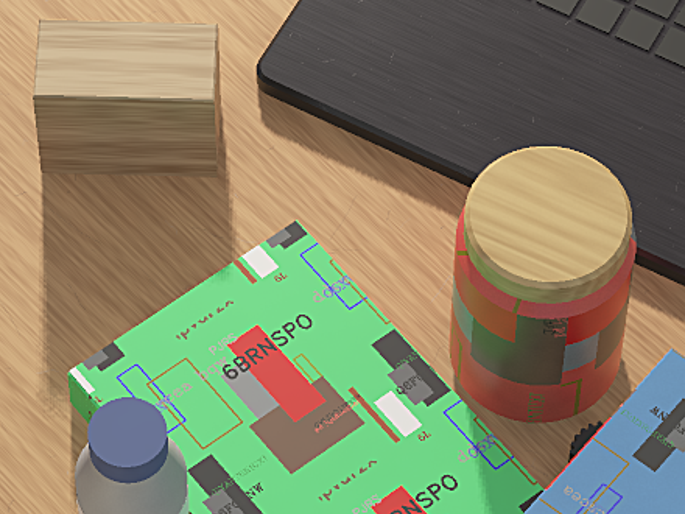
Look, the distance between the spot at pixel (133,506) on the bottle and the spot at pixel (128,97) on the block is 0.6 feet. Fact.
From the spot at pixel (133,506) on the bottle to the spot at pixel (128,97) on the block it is 0.6 feet.
